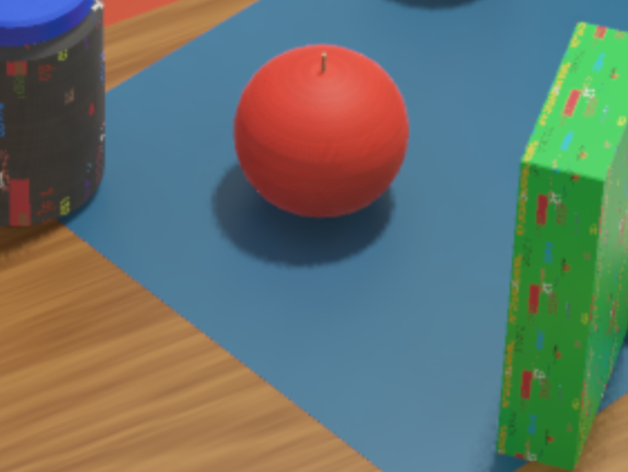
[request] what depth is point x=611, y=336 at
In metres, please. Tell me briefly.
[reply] That's 2.01 meters.
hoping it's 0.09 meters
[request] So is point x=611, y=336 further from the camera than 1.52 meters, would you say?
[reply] yes
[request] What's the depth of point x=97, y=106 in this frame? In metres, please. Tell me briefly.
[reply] It's about 2.08 meters away.
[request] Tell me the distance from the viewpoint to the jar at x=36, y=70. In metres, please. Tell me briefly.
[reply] Looks like 2.03 meters.
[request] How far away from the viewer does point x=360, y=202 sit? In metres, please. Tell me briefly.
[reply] The camera is 2.09 meters from point x=360, y=202.
